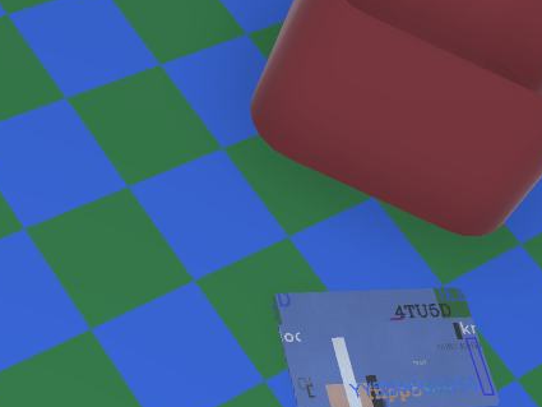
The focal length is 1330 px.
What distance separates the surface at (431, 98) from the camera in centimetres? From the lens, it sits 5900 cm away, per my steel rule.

Roughly 52 cm. The 5900 cm figure must have the wrong number or unit.

